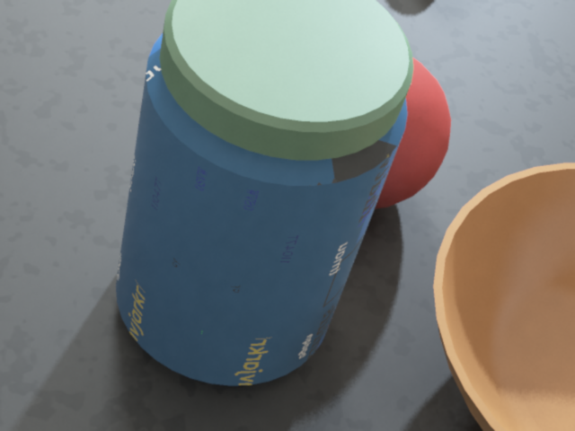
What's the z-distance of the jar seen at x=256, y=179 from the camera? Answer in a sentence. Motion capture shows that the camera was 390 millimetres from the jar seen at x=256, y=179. The camera depth at the jar seen at x=256, y=179 is 390 millimetres.
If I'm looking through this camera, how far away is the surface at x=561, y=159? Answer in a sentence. The depth of the surface at x=561, y=159 is 634 millimetres.
